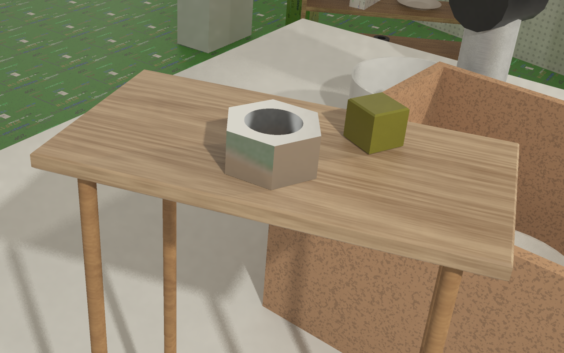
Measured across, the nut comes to 38 mm.
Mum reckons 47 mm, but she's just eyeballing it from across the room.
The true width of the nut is 38 mm.
